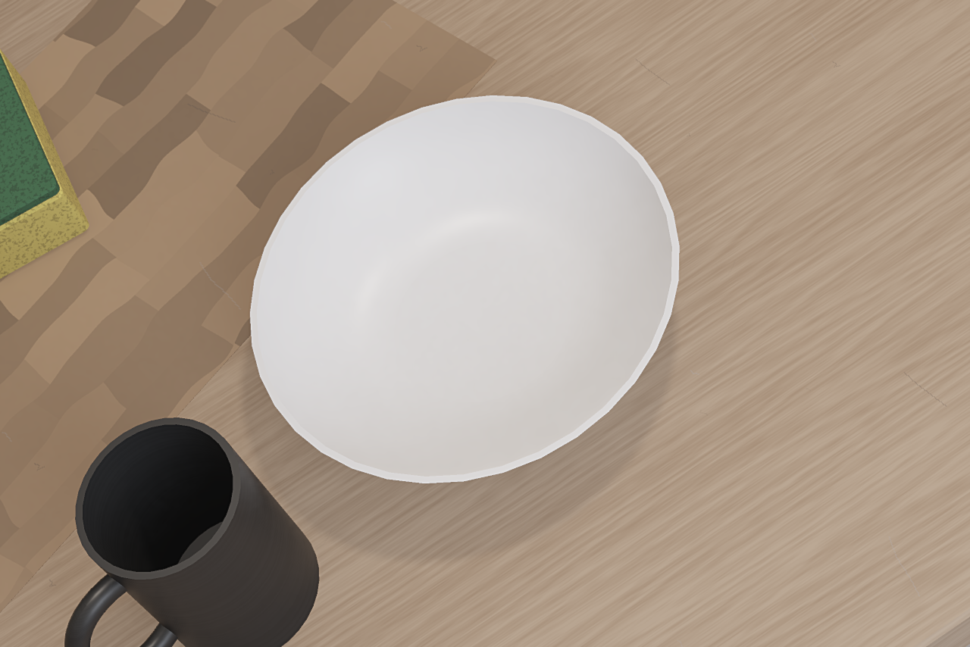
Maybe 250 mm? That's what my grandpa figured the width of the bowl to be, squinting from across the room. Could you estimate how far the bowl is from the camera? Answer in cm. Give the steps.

Real size ≈ 18.4 cm
Edges: (272, 400), (657, 178)
Apparent size = √((657 - 272)² + (400 - 178)²) = 444 px
Focal length ≈ 2140 px
Distance from the camera = focal length · real size / apparent size = 2140 · 18.4 / 444 = 88.7 cm
